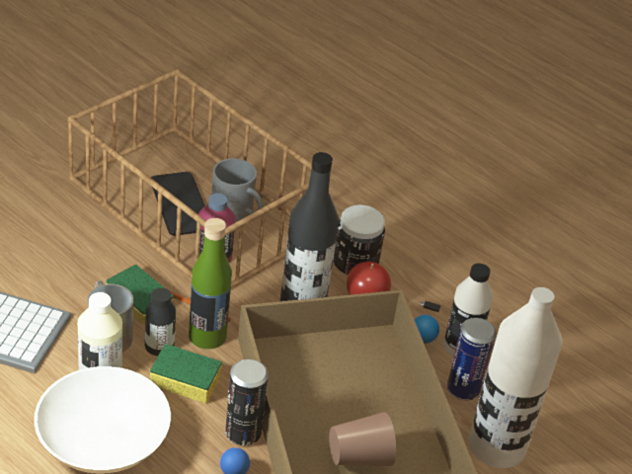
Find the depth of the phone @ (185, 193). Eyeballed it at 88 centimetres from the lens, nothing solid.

Close to 228 centimetres.

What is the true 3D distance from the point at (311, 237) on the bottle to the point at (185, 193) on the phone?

Roughly 39 centimetres.

